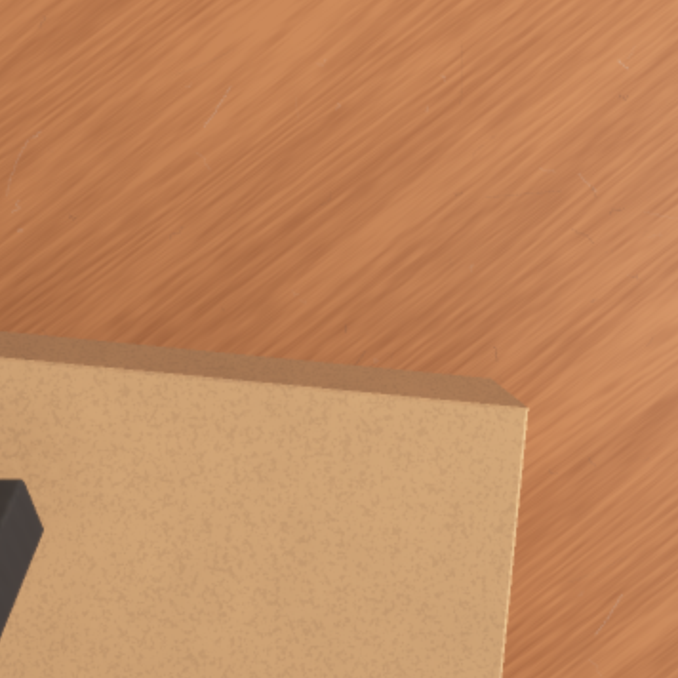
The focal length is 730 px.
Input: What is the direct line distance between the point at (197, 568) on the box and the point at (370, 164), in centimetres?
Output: around 13.1 cm
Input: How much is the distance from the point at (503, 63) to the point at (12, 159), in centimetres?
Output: around 16.4 cm
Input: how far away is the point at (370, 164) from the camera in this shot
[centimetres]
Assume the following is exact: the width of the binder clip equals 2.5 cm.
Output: around 23.5 cm
